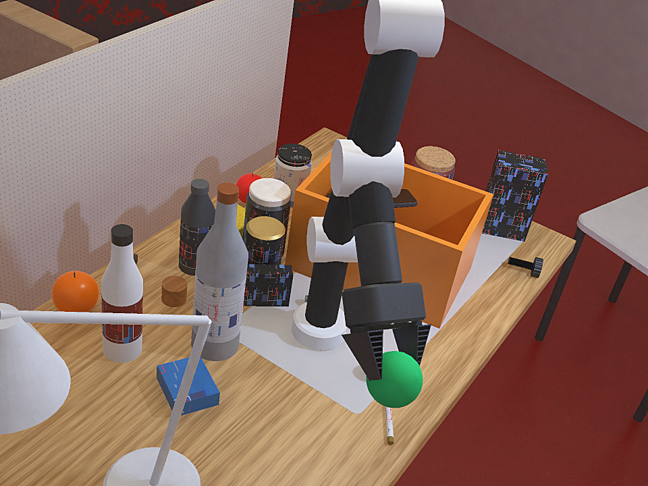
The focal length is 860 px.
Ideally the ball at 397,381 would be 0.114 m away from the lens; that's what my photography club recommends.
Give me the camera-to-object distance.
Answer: ~0.977 m
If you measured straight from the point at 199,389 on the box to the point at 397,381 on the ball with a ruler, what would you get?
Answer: ~0.389 m
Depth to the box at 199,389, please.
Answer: ~1.254 m
